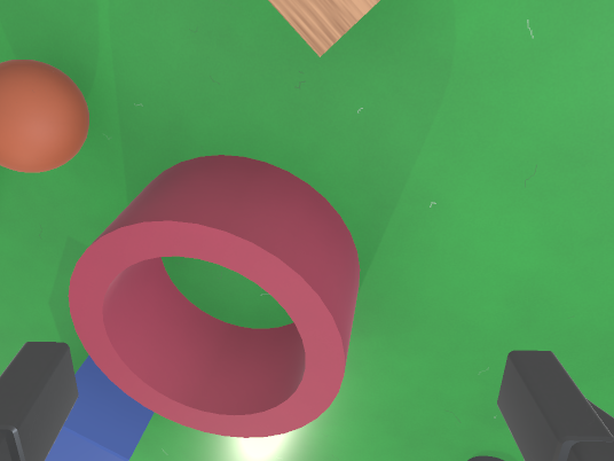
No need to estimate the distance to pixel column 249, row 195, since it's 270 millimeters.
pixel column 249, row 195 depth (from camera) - 270 millimeters
